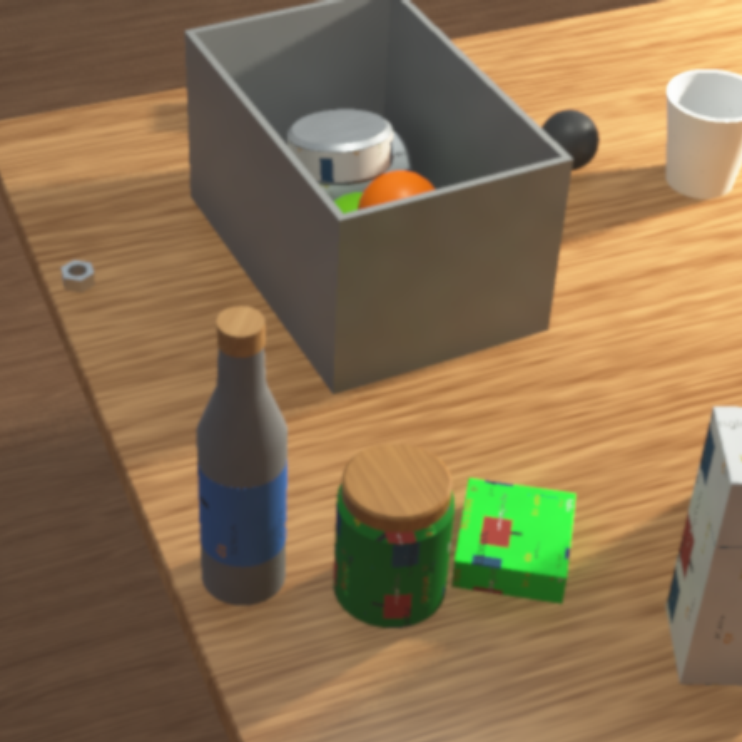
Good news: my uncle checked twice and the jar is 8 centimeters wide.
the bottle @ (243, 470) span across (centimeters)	6
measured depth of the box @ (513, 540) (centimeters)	125
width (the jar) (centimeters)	8
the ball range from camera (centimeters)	162
